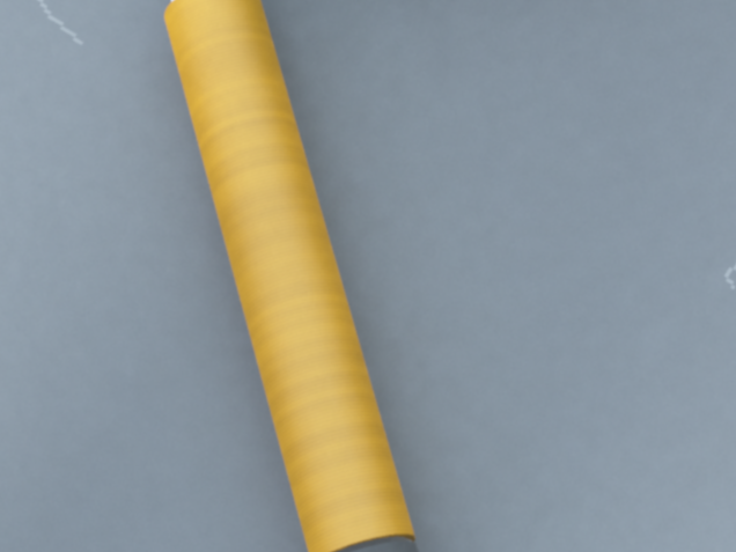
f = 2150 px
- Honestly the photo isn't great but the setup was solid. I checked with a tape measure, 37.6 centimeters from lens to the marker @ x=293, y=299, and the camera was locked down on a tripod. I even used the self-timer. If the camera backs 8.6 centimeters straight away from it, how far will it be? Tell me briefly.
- Going by the figure you gave, it's 46.2 centimeters.
